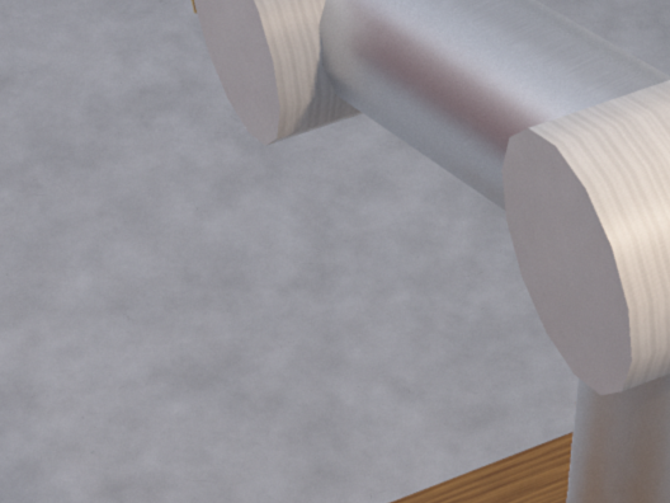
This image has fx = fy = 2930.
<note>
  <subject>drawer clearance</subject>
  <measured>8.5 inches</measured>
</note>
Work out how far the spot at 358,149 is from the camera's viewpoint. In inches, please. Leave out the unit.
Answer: 115.2
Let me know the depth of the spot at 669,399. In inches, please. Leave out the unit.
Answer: 45.4
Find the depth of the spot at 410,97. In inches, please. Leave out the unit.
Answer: 48.5
